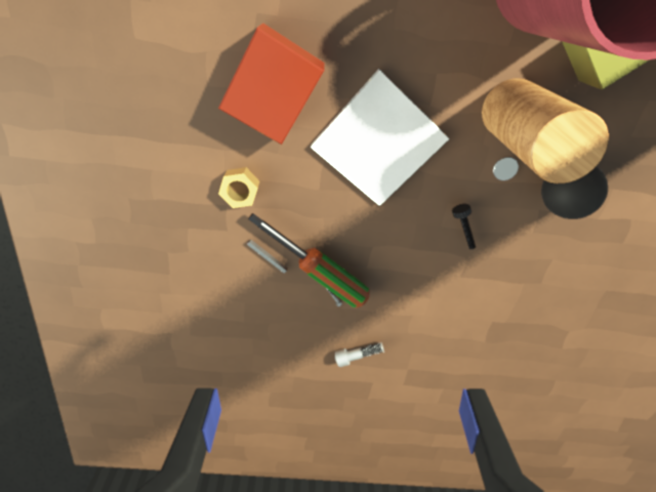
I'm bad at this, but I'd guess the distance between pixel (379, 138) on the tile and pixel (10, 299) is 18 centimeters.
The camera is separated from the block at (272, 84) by 27.9 centimeters.
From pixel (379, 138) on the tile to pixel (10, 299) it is 120.3 centimeters.
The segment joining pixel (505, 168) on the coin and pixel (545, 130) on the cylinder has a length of 10.5 centimeters.
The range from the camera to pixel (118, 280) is 39.1 centimeters.
